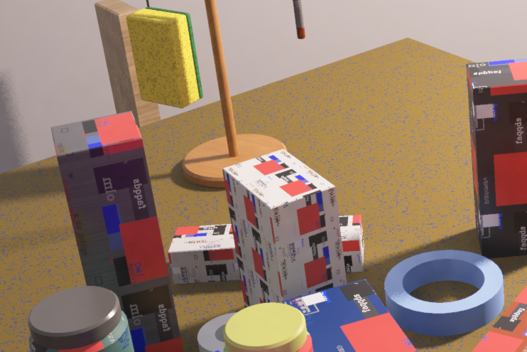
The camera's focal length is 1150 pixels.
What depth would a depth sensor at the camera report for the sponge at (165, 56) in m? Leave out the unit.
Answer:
1.31
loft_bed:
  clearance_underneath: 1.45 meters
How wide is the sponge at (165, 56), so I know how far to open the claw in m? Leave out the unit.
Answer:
0.08
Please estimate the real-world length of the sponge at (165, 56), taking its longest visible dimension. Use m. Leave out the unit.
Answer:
0.11
